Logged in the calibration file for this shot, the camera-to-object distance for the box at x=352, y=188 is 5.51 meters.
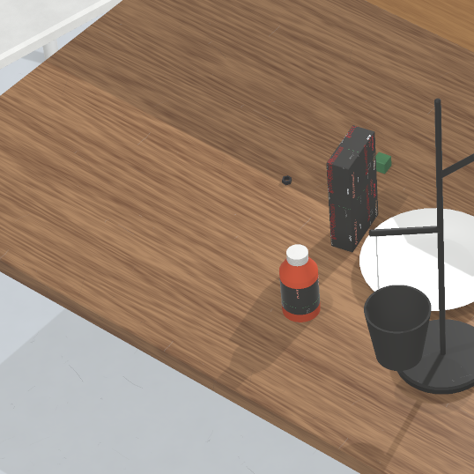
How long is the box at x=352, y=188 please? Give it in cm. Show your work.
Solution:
Distance = 551.0 cm (given)
Edges: (349, 129), (354, 248)
Apparent size = sqrt((354 - 349)^2 + (248 - 129)^2) = 119 px
Focal length: about 2840 px
Real size = distance * apparent size / focal length = 551.0 * 119 / 2840 = 23.1 cm
